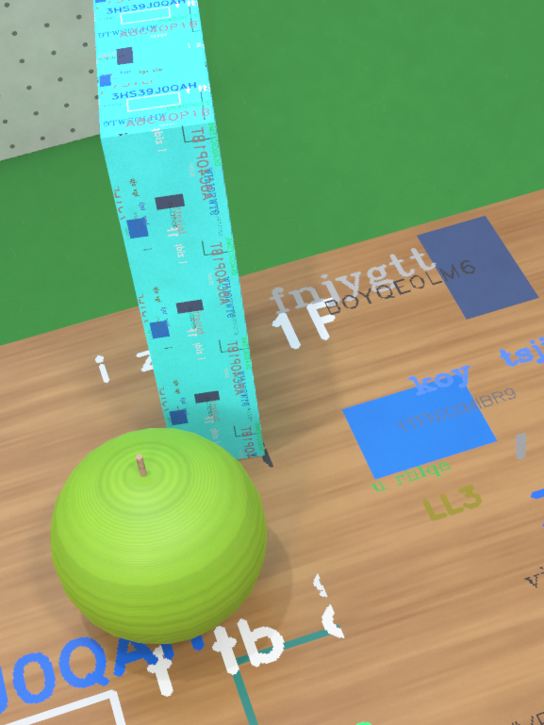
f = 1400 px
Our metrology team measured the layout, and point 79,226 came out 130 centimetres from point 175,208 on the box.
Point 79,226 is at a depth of 172 centimetres.
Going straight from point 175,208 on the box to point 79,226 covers 130 centimetres.
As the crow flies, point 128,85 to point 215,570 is 15 centimetres.
